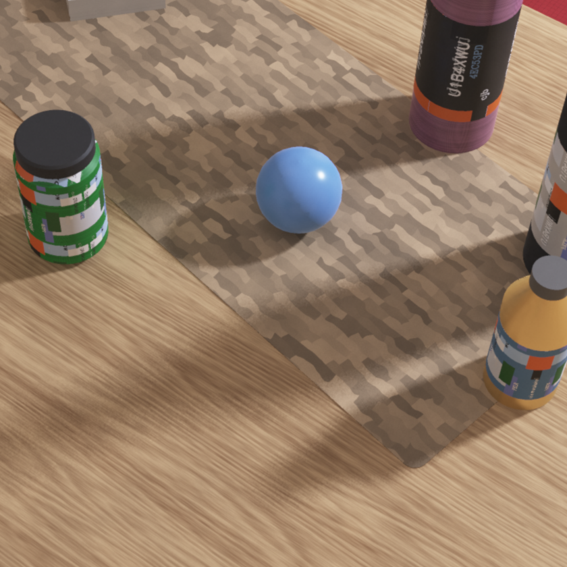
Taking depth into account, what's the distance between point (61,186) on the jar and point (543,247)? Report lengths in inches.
15 inches
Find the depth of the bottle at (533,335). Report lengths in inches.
39 inches
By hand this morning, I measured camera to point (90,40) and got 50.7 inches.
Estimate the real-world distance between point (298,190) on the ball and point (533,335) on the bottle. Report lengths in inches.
9.1 inches
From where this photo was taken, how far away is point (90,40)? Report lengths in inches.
50.7 inches
